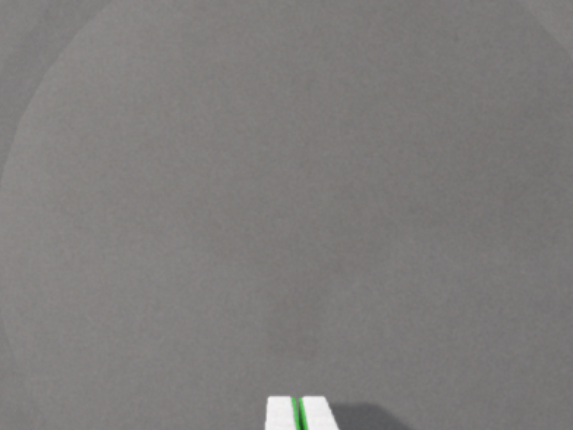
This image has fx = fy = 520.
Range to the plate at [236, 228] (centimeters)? 12.4cm
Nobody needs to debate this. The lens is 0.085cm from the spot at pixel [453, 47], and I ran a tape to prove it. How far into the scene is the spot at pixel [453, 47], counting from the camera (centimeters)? It looks closer to 12.9cm, so I'd double-check that 0.085cm.
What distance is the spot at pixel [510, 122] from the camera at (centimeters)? 12.9cm
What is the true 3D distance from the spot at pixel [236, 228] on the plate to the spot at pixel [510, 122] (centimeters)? 6.9cm
